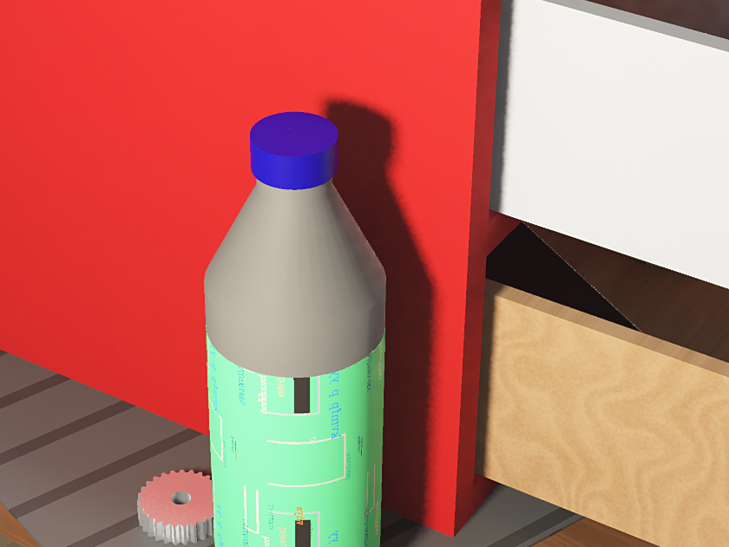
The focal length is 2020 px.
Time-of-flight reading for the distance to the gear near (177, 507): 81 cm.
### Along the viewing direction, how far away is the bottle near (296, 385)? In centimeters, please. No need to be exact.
71

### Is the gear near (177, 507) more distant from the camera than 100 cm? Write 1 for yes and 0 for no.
0

